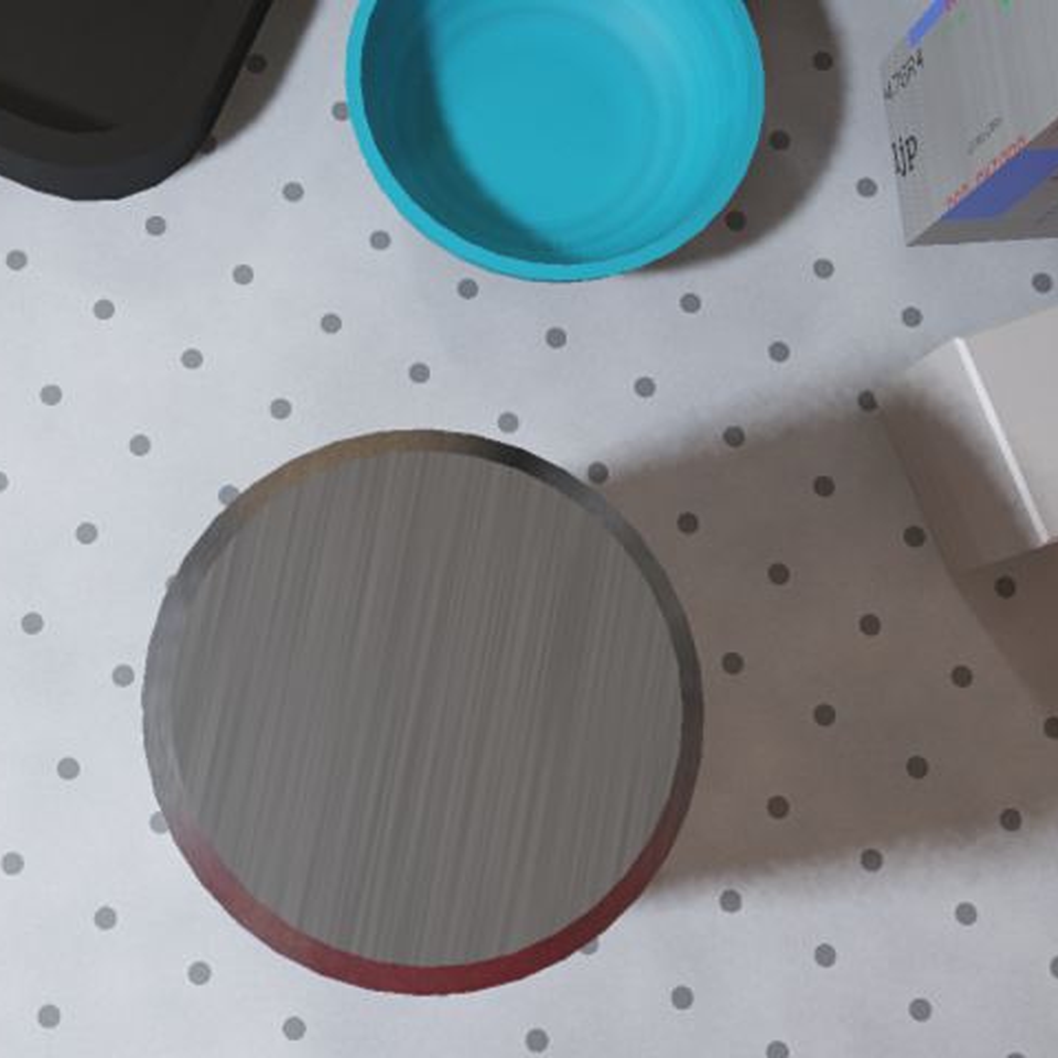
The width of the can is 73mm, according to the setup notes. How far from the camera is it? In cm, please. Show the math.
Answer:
True size: about 7.3 cm, as given
Edges: (222, 511), (622, 912)
Size in the image = sqrt((622 - 222)^2 + (912 - 511)^2) = 566 px
Focal length: about 1620 px
Depth = focal length * true size / size in the image = 1620 * 7.3 / 566 = 20.9 cm
